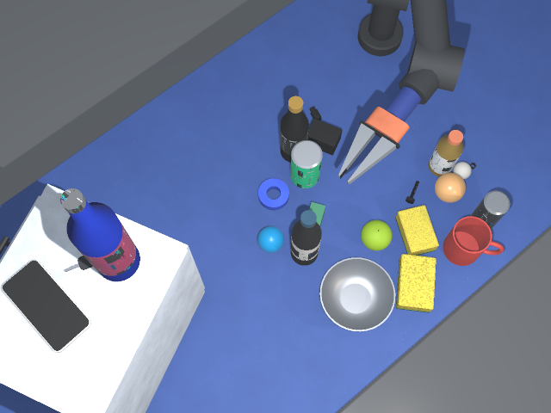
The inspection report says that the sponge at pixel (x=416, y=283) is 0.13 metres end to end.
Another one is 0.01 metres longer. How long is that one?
It works out to 0.14 metres.

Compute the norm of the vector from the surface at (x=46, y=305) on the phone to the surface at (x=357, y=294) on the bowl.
0.72 metres

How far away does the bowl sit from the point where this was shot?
It's 1.7 metres away.

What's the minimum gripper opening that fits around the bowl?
0.17 metres wide.

